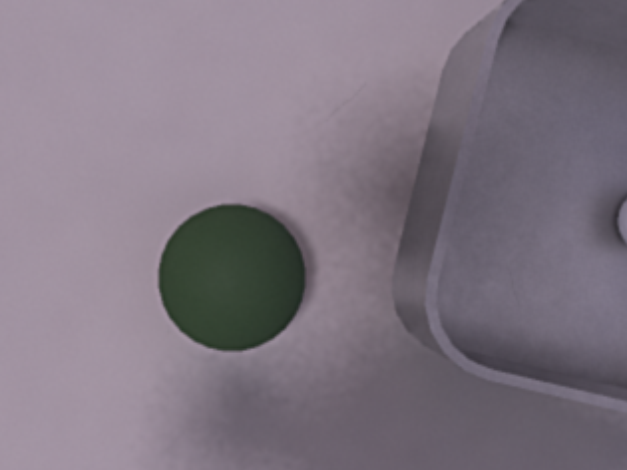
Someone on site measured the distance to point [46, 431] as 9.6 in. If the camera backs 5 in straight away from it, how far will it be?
14.6 in
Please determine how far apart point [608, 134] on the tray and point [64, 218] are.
7 in
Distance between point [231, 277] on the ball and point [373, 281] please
2.5 in
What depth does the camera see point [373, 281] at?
10 in
